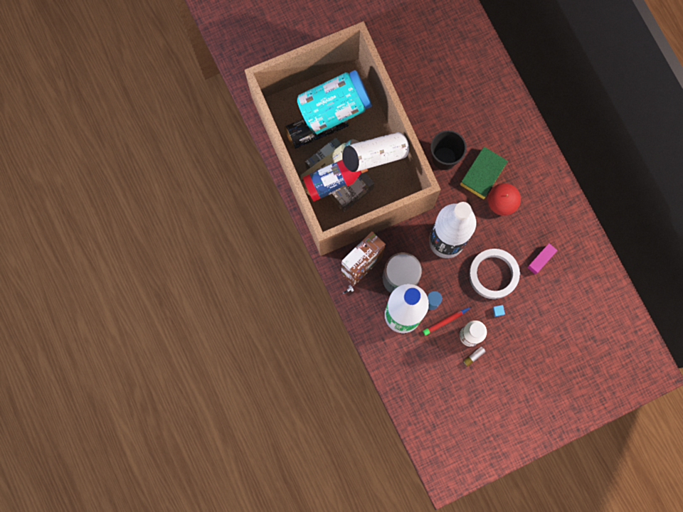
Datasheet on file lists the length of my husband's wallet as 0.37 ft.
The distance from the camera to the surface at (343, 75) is 7 ft.
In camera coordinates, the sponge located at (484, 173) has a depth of 7 ft.
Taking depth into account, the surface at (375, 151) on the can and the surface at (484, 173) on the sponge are 1 ft apart.
